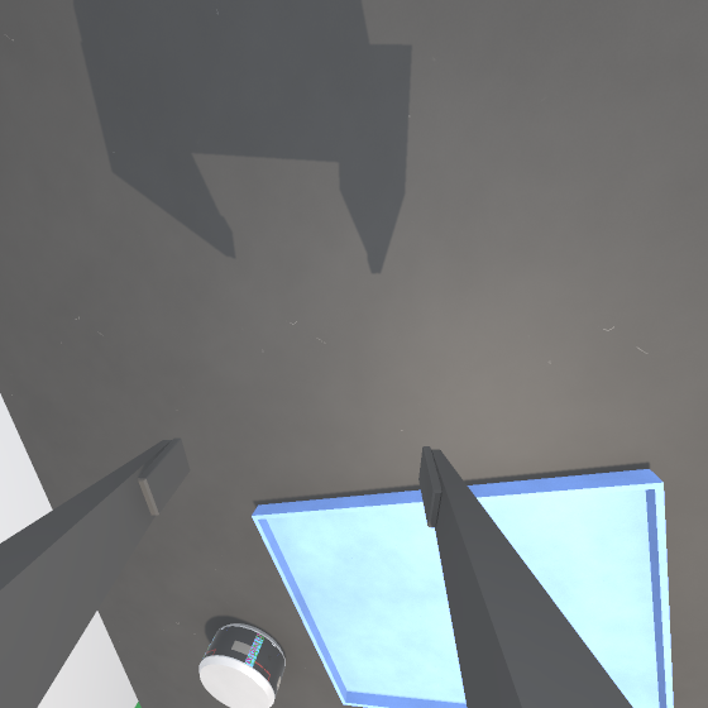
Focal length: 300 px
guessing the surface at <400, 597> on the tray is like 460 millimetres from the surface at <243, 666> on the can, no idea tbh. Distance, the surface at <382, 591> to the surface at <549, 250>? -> 289 millimetres
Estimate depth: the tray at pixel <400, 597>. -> 258 millimetres
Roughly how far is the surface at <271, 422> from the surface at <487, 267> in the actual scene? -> 182 millimetres
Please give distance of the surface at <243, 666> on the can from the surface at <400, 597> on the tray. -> 178 millimetres
